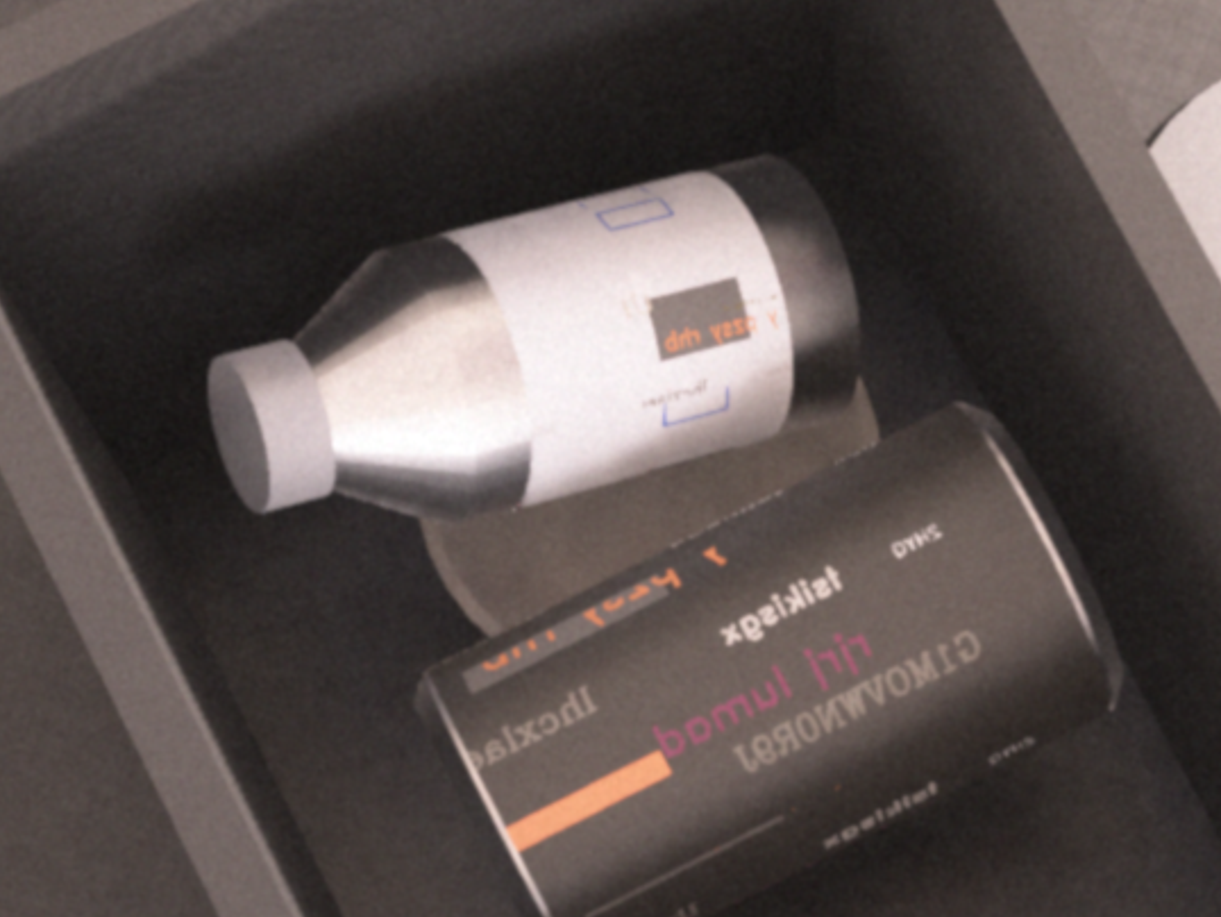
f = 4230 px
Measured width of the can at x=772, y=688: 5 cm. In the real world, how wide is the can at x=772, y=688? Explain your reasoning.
Real span = 5.0 cm (from the question)
There's nothing to calculate: the width is 5.0 cm.
